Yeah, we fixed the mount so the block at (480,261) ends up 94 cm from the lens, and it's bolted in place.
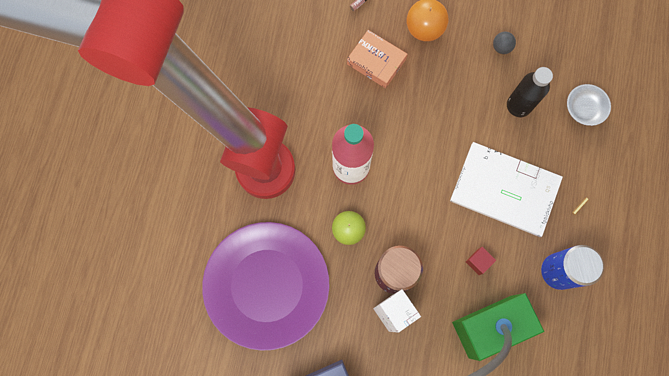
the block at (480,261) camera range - 94 cm
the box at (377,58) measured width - 8.1 cm
